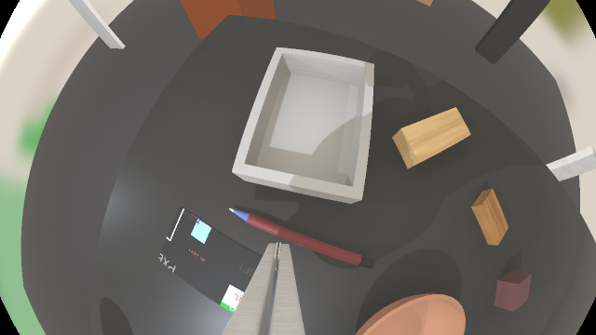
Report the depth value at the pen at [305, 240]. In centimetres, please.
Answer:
12.8
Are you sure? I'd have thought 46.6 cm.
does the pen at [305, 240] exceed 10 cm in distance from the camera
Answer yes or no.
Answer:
yes
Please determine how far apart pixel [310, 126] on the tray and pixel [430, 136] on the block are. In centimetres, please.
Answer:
9.6
